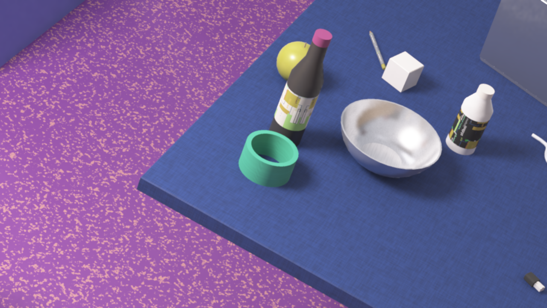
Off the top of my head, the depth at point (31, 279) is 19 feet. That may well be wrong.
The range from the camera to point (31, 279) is 10.8 feet.
